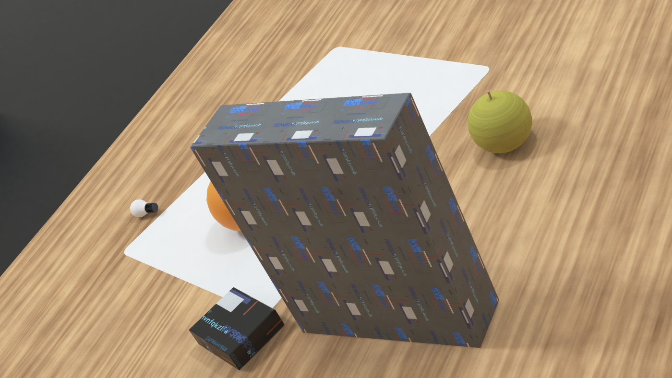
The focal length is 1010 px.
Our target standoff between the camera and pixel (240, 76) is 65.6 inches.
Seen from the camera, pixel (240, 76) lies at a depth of 55.8 inches.
